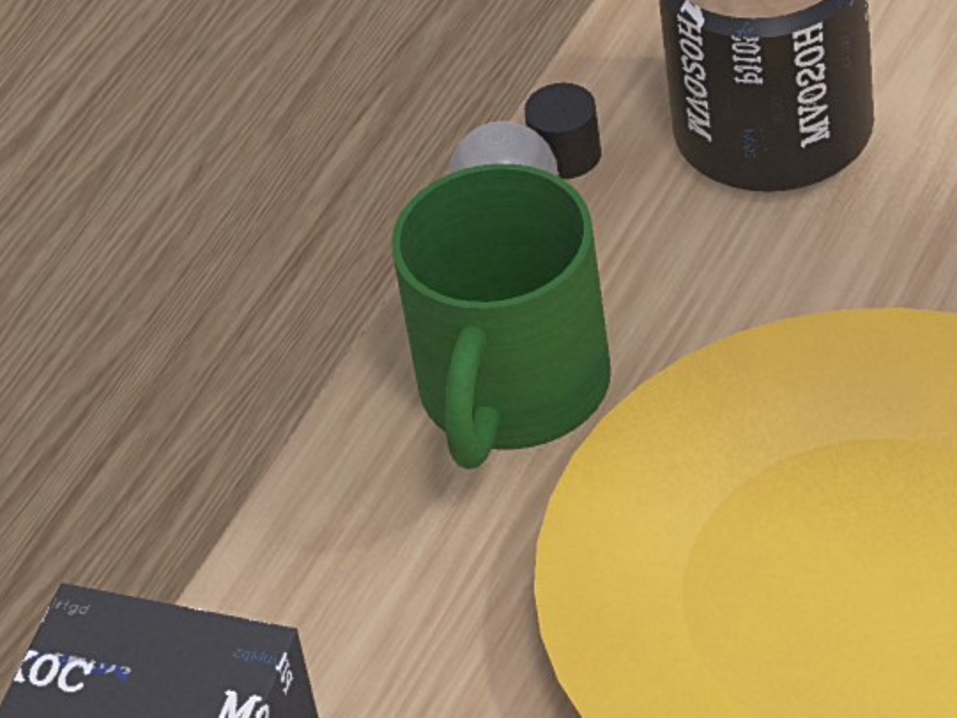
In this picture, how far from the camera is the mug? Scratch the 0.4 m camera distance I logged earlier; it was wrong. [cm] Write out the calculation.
Real size: about 10.4 cm
Edges: (478, 167), (531, 447)
Apparent size = sqrt((531 - 478)^2 + (447 - 167)^2) = 285 px
Focal length: about 3430 px
Depth = focal length * real size / apparent size = 3430 * 10.4 / 285 = 125.2 cm
